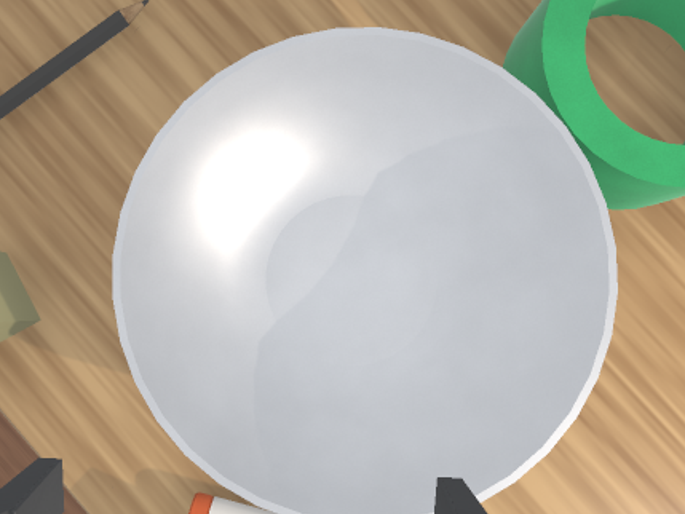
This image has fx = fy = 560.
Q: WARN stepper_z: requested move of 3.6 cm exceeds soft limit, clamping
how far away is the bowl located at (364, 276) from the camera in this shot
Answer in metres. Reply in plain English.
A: Its depth is about 0.257 metres.
